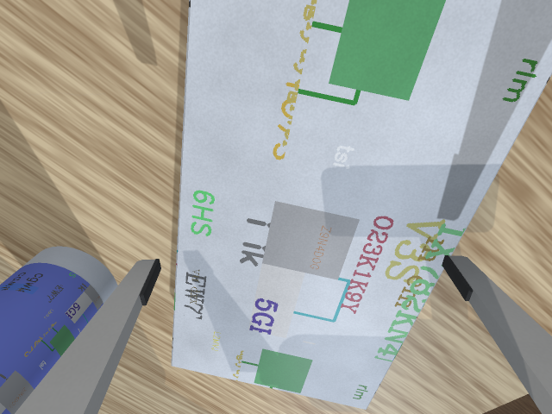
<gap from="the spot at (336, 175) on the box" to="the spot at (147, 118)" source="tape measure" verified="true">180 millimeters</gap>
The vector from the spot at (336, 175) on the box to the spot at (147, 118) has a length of 180 millimeters.
